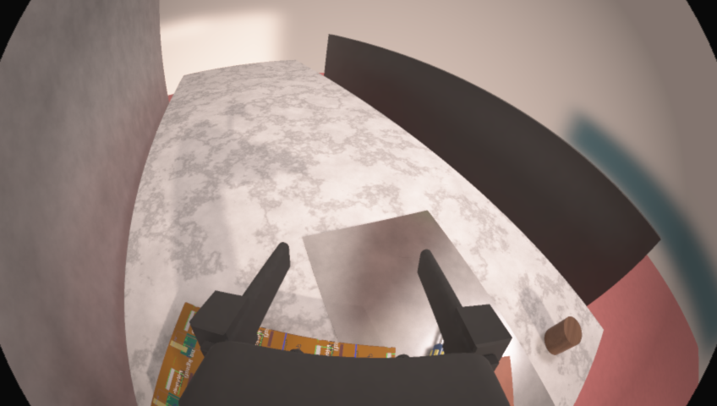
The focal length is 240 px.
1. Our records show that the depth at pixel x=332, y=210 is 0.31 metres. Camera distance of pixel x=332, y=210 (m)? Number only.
0.31
